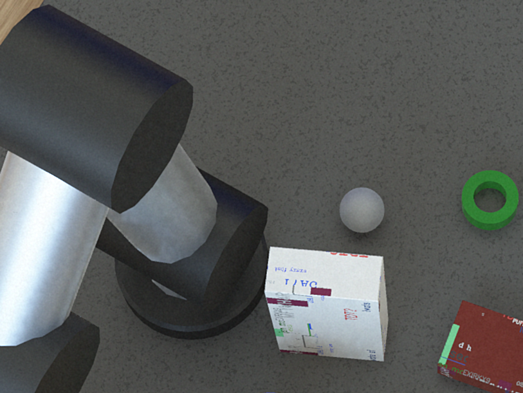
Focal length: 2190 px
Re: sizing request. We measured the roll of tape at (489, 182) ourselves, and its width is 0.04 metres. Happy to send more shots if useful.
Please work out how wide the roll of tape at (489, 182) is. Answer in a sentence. The roll of tape at (489, 182) measures 0.04 metres across.
